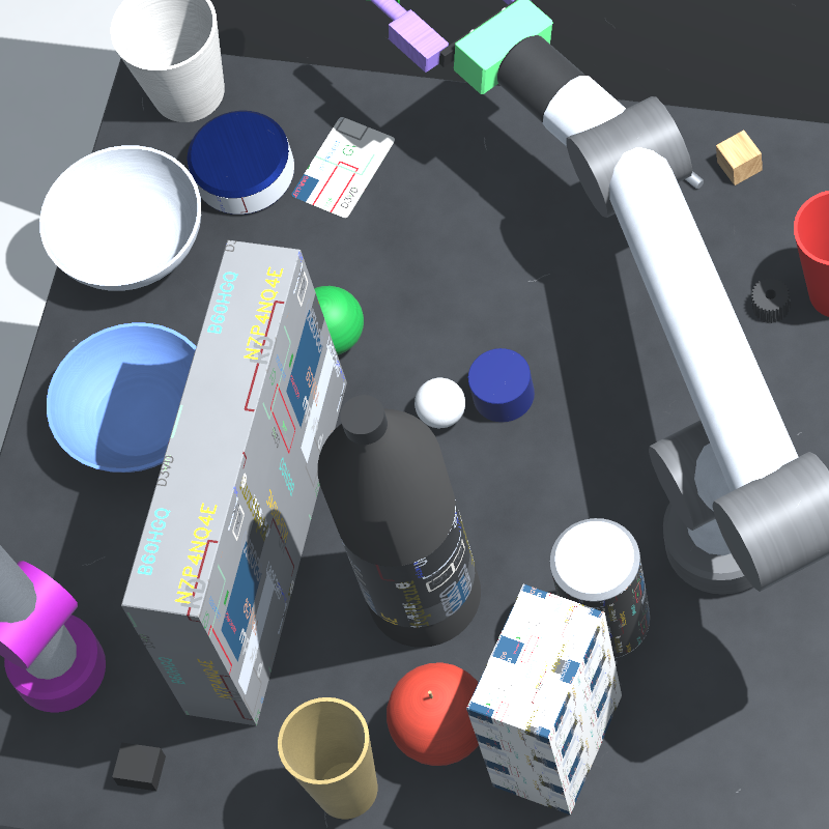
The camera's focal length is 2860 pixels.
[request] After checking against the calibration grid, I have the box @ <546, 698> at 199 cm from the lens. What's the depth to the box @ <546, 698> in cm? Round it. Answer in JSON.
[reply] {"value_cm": 199}
